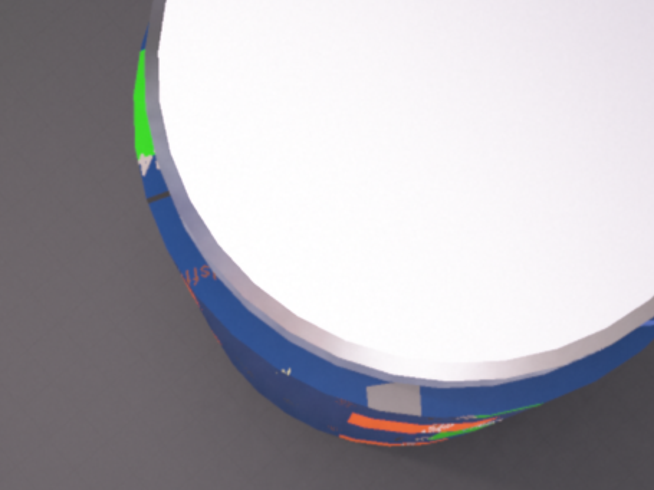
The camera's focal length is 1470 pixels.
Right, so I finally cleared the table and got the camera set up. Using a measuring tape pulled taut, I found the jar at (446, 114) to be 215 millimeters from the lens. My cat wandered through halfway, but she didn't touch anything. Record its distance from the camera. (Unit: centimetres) 21.5
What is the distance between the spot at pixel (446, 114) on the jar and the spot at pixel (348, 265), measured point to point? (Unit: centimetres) 2.7
